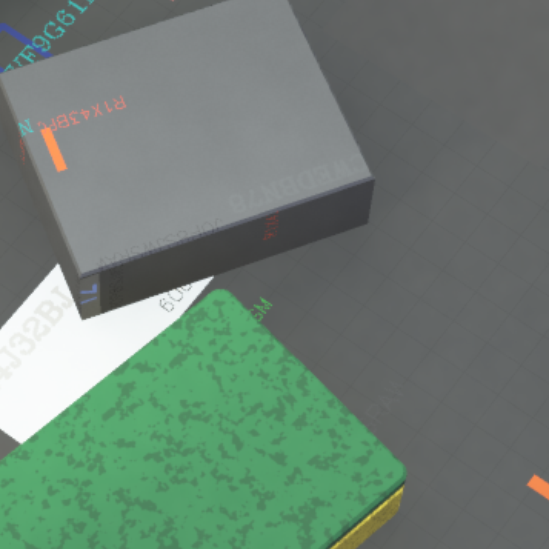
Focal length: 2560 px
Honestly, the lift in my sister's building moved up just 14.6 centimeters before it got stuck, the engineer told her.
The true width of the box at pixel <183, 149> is 8.9 centimeters.
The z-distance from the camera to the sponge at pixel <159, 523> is 65.9 centimeters.
